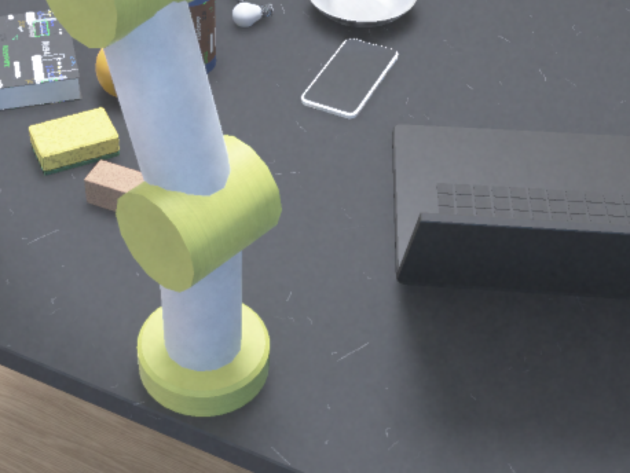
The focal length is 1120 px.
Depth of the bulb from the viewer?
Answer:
1.43 m
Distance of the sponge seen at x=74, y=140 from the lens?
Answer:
1.23 m
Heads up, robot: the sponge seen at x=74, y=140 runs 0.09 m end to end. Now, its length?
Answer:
0.09 m
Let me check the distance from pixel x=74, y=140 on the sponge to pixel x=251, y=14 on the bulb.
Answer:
0.32 m
